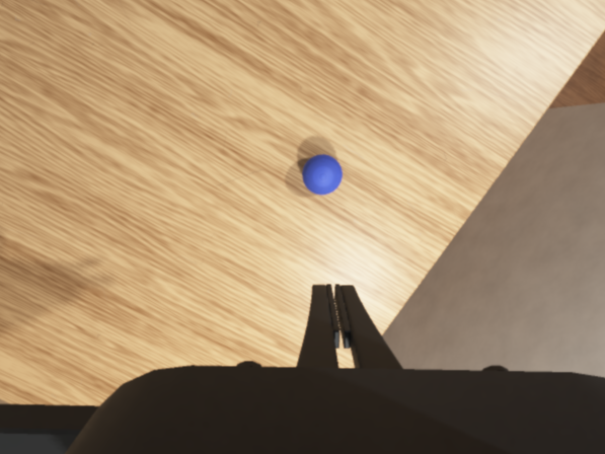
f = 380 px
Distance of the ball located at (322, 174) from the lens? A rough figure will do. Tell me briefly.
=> It's 36 cm away.
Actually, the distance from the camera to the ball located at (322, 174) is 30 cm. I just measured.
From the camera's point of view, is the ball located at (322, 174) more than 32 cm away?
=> No
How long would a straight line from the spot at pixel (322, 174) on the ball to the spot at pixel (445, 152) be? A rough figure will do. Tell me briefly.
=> It comes to 11 cm.
